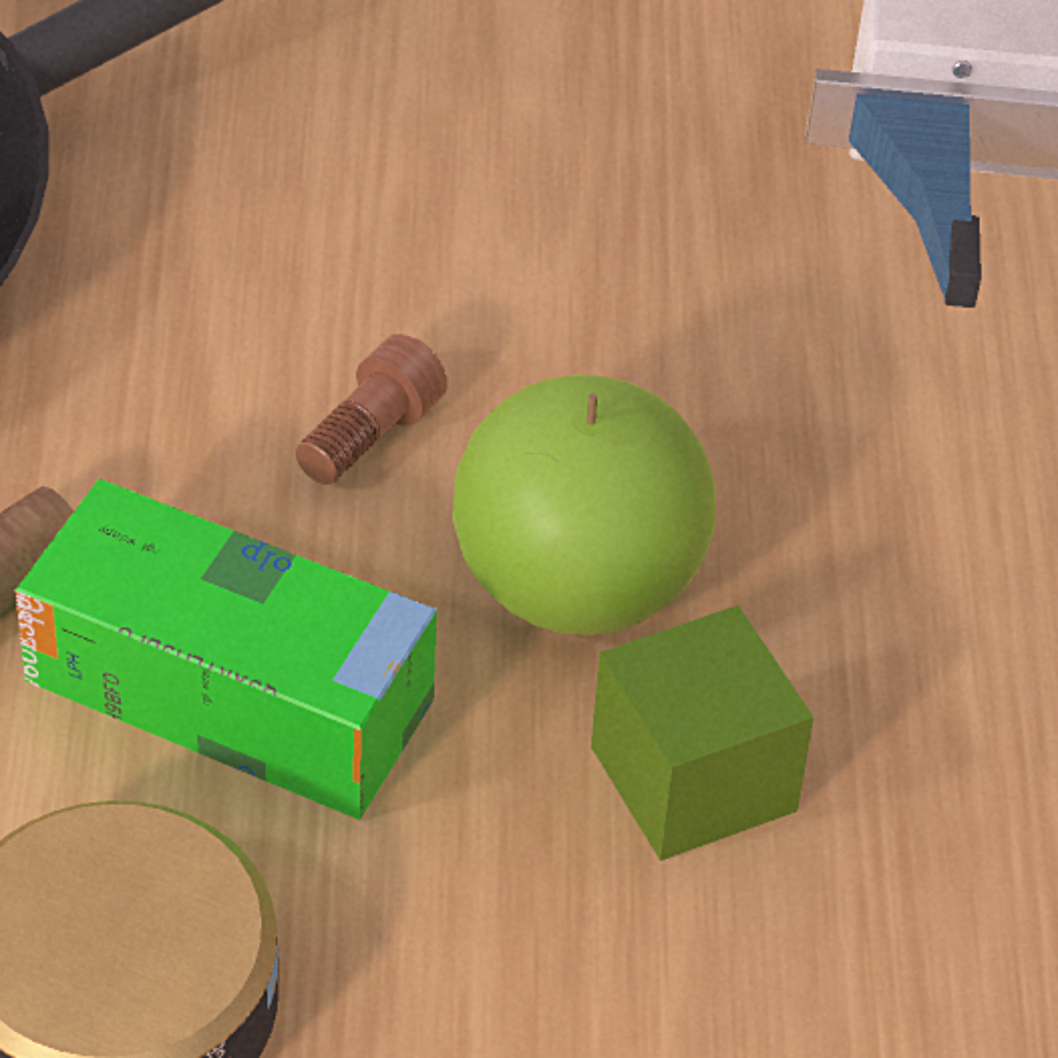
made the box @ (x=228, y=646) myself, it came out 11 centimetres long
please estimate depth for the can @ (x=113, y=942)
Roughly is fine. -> 81 centimetres
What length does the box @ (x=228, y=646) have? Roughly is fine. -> 11 centimetres
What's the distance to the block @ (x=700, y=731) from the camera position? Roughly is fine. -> 84 centimetres
